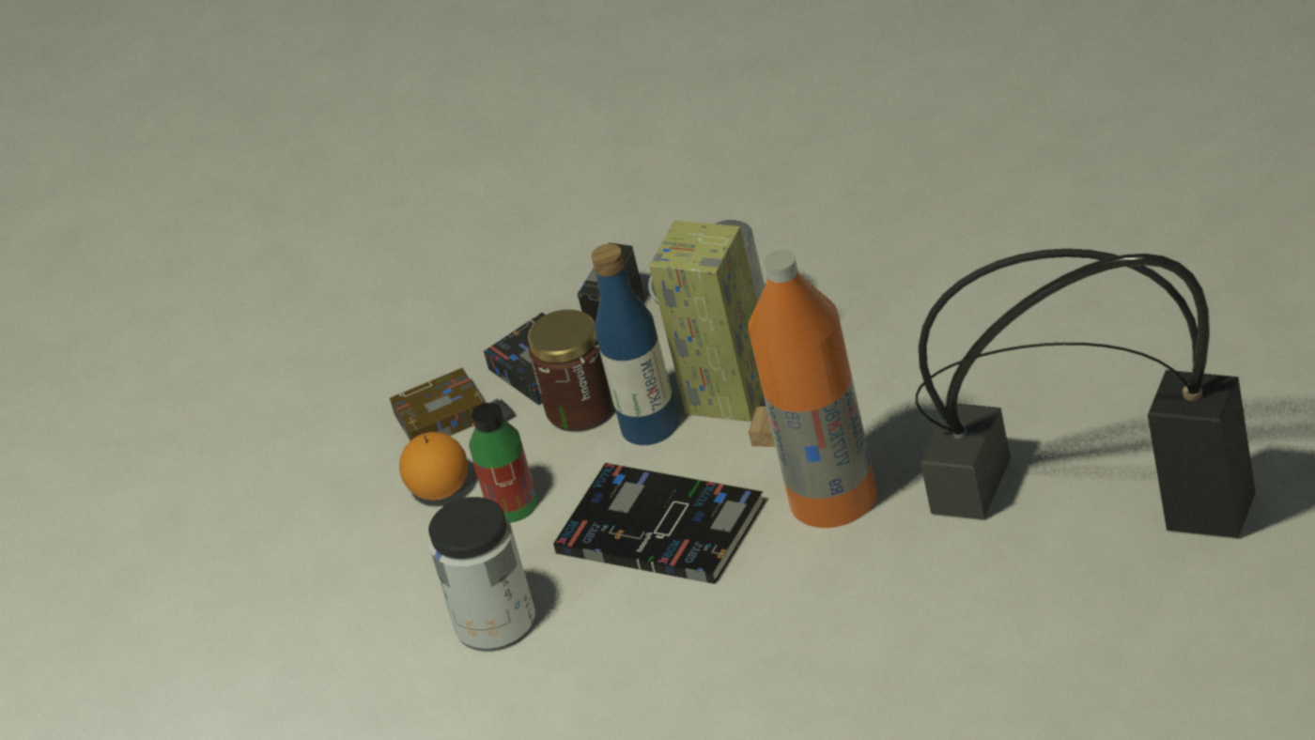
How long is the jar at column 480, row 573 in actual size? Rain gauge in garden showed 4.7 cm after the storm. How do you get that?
Distance ≈ 478.0 cm
Edges: (459, 498), (501, 645)
Span in pixels = sqrt((501 - 459)^2 + (645 - 498)^2) = 153 px
Focal length ≈ 4920 px
Real span = distance * span in pixels / focal length = 478.0 * 153 / 4920 = 14.9 cm
